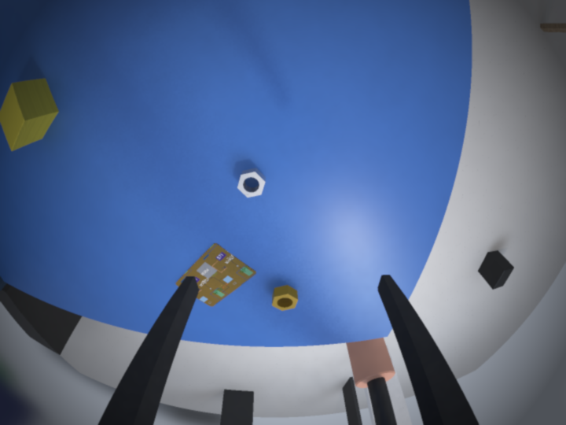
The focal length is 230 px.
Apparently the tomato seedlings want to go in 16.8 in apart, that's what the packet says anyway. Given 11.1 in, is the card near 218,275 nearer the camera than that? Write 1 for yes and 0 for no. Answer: 1
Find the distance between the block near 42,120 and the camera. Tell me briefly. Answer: Its depth is about 4.8 in.
